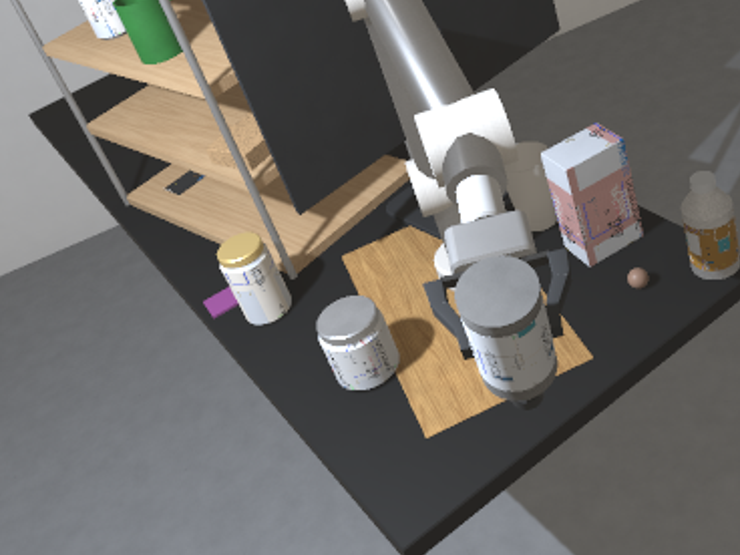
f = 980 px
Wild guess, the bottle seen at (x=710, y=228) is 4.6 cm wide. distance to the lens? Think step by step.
Real span ≈ 6.0 cm
Edge pixels: (684, 229), (734, 221)
Span in the image = √((734 - 684)² + (229 - 221)²) = 51 px
Depth = focal length × real span / span in the image = 980 × 6.0 / 51 = 115.3 cm
